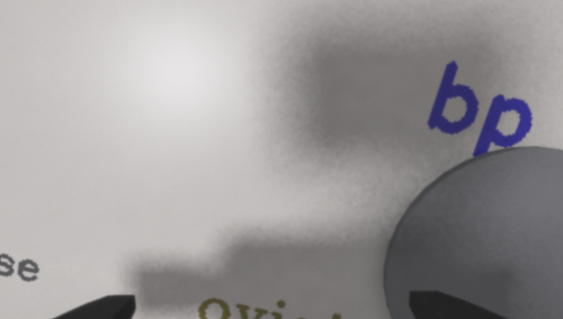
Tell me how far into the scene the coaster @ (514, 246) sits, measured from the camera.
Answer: Approximately 0.126 m
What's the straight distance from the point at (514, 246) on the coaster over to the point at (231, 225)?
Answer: Approximately 0.093 m
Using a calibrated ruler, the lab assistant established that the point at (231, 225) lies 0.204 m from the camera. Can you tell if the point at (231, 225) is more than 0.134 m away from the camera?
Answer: Yes
